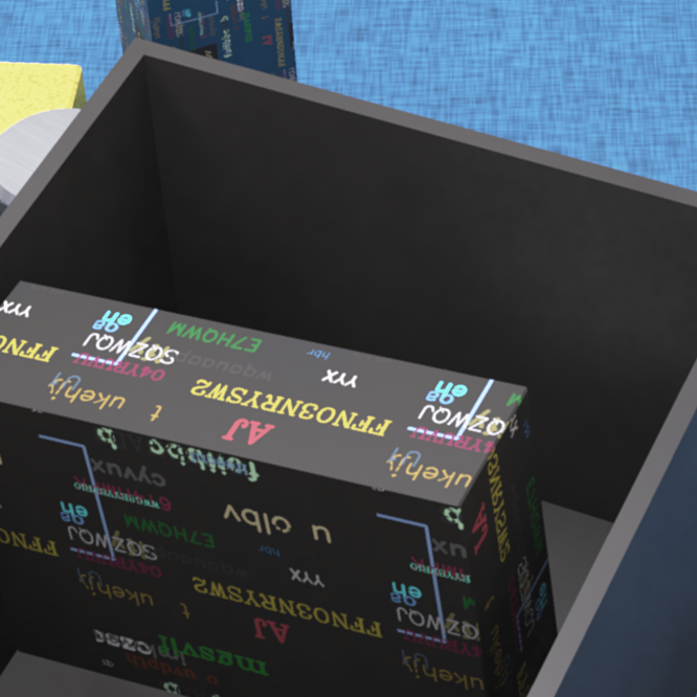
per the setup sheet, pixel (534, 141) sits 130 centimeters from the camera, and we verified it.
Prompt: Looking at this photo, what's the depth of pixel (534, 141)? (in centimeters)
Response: 130 cm

